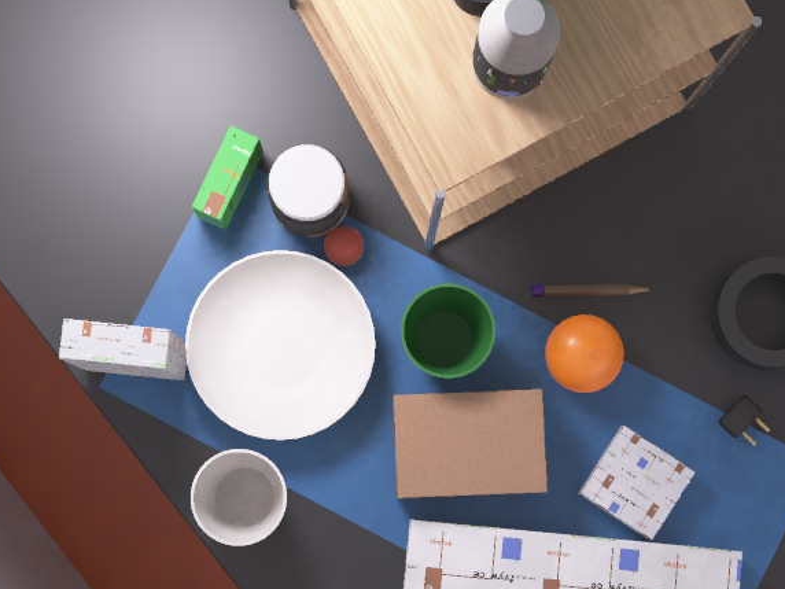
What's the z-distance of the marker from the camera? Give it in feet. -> 6.6 feet.
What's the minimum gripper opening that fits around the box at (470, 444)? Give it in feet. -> 0.3 feet.
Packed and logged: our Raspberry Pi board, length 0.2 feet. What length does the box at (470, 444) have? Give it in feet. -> 0.5 feet.
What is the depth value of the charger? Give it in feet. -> 6.5 feet.
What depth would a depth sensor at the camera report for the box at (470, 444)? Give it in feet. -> 6.3 feet.
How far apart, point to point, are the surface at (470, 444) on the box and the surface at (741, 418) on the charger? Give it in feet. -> 0.9 feet.
